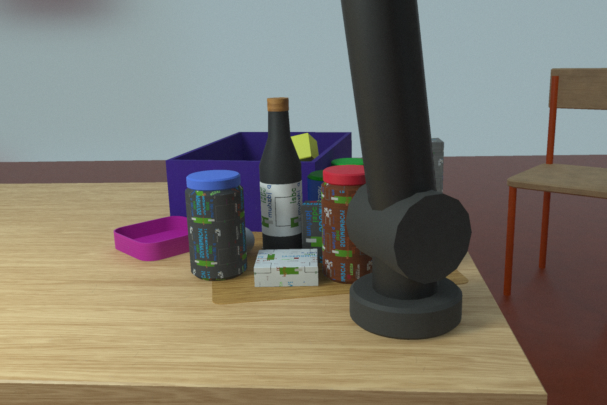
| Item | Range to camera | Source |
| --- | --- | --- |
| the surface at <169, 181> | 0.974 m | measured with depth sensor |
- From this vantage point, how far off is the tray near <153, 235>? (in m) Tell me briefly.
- The camera is 0.945 m from the tray near <153, 235>.
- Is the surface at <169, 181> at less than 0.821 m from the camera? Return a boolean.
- false
